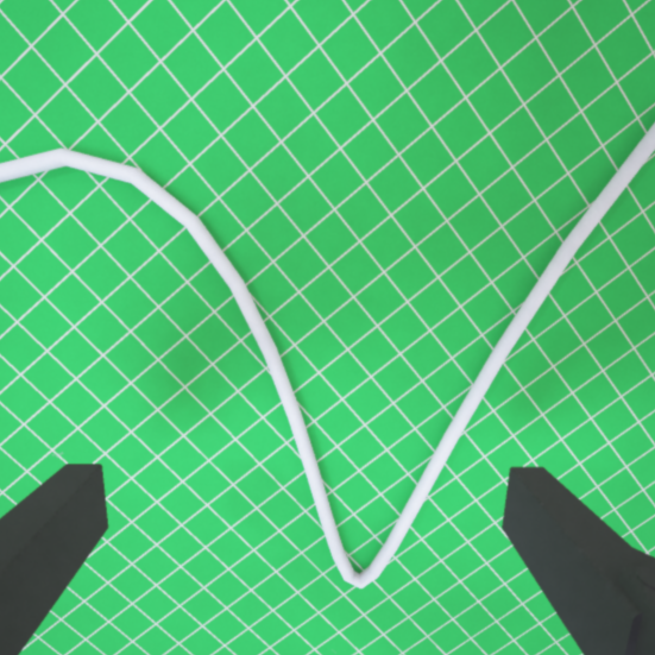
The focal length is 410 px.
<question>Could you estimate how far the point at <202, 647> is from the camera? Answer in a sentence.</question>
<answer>It's roughly 16 cm from the lens.</answer>
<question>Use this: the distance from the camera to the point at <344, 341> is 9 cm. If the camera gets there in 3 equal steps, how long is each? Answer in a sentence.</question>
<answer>That comes to 3 cm.</answer>
